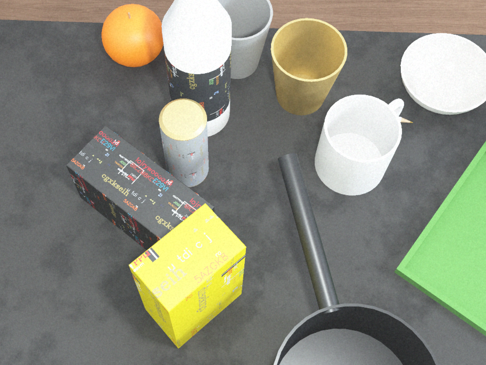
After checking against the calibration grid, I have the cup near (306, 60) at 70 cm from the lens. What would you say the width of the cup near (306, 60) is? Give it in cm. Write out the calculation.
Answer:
Distance = 70.0 cm (from the question)
Endpoints: (271, 47), (334, 81)
Apparent size = sqrt((334 - 271)**2 + (81 - 47)**2) = 72 px
Focal length ~ 710 px
Physical size = distance * apparent size / focal length = 70.0 * 72 / 710 = 7.1 cm
